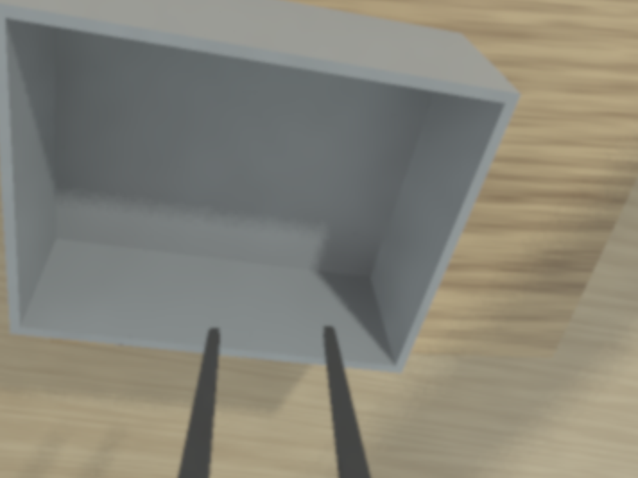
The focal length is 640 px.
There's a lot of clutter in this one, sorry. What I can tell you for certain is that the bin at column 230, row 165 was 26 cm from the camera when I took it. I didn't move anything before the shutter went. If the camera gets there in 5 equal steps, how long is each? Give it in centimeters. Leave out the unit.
5.2
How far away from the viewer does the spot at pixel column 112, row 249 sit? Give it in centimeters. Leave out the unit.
27.3
